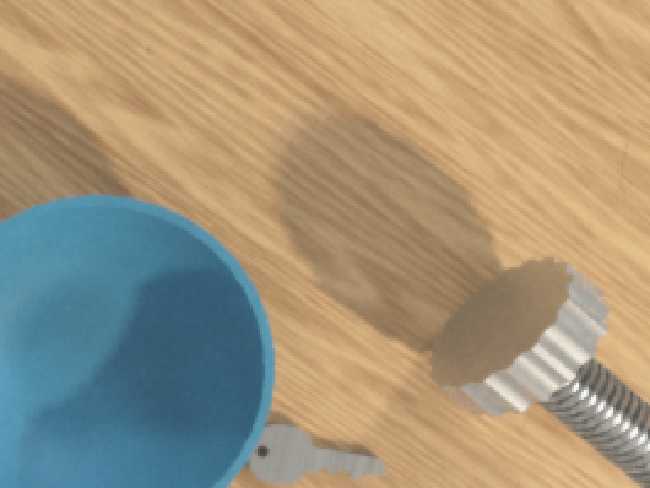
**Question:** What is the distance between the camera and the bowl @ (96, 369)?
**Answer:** about 25.4 cm

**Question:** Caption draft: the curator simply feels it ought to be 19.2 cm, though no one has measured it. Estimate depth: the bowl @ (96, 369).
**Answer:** about 25.4 cm

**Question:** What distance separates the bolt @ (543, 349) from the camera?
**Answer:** about 24.8 cm

